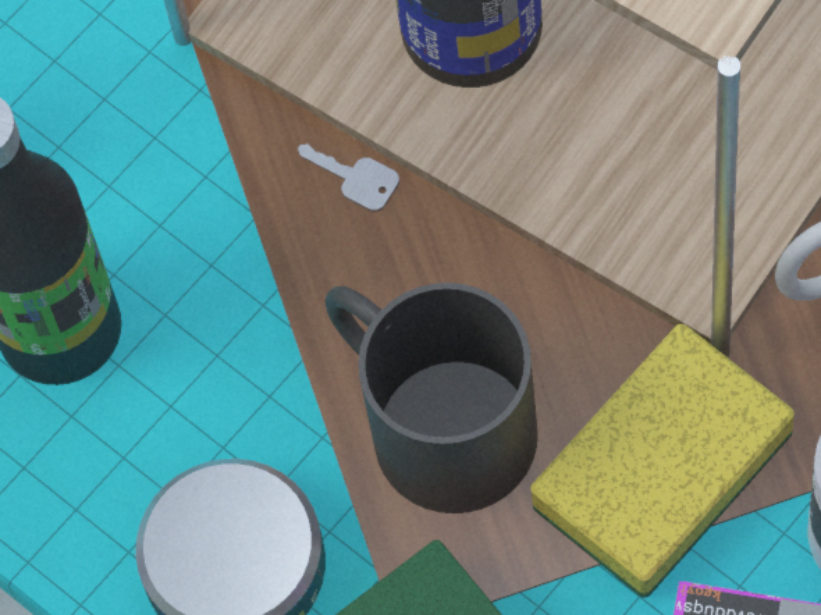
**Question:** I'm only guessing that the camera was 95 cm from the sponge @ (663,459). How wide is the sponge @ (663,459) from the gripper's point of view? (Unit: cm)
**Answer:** My estimate is 7 cm.

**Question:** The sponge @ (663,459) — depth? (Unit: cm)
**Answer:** Looks like 177 cm.

